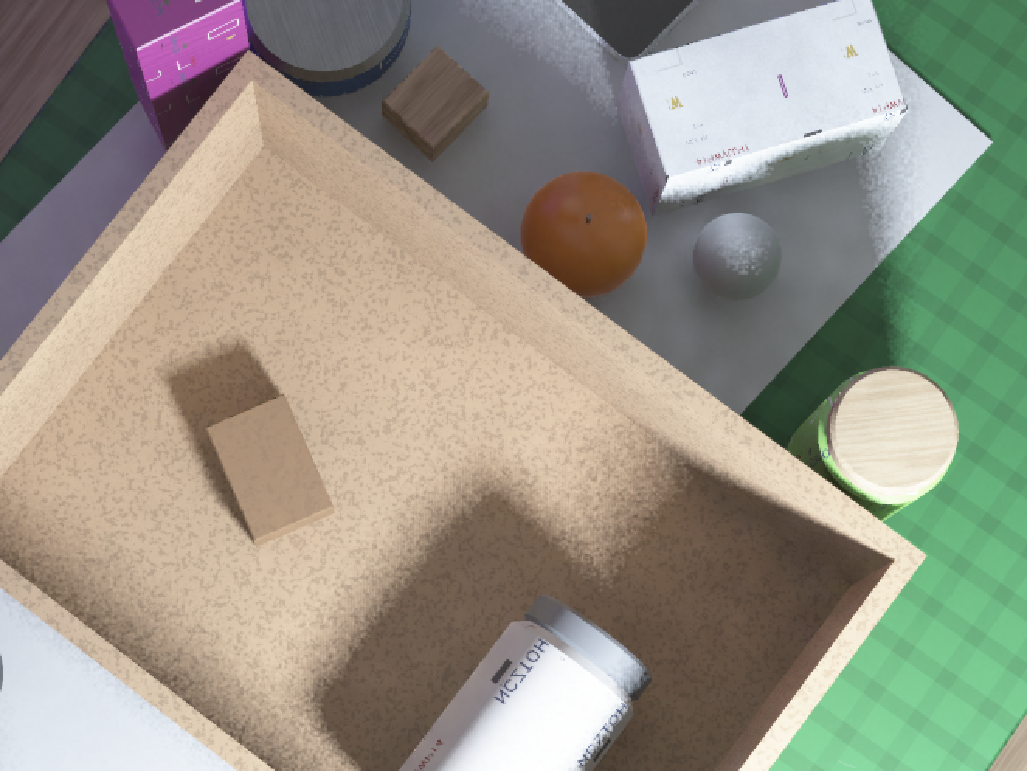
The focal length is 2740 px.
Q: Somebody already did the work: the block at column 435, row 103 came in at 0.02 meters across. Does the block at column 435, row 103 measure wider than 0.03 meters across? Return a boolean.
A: false
